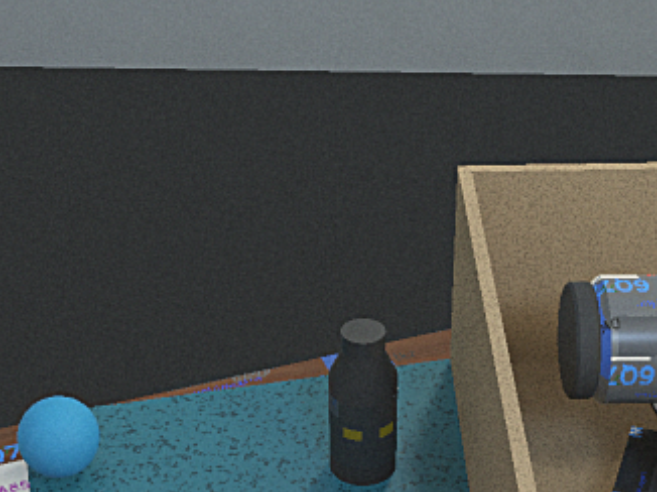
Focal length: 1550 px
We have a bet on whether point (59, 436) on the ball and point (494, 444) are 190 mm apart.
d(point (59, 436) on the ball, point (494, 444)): 313 mm.
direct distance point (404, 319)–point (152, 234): 585 mm.
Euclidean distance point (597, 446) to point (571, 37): 2709 mm.
